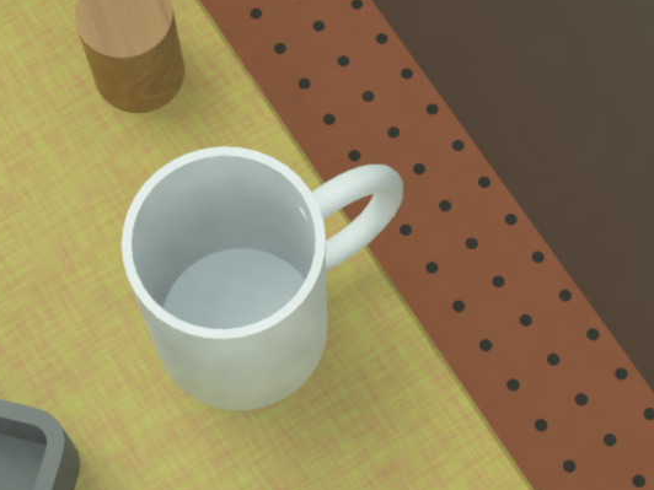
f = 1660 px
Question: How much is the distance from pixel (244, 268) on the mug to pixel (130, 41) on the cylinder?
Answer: The distance is about 0.094 meters.

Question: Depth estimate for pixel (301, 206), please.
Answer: Depth: 0.548 meters.

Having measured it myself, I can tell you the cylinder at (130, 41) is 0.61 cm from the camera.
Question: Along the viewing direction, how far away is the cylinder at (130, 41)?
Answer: 0.61 cm can't be right. It looks like about 0.606 meters.

